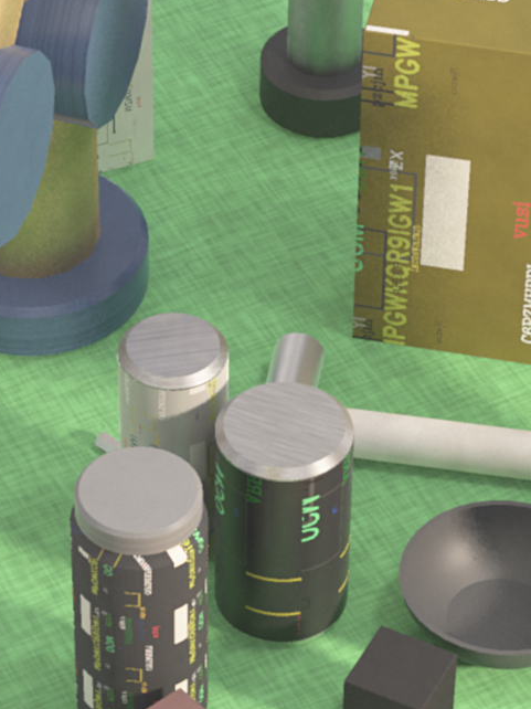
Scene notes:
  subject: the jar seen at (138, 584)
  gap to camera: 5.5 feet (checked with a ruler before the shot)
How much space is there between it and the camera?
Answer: 5.5 feet
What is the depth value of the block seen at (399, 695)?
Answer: Roughly 5.7 feet
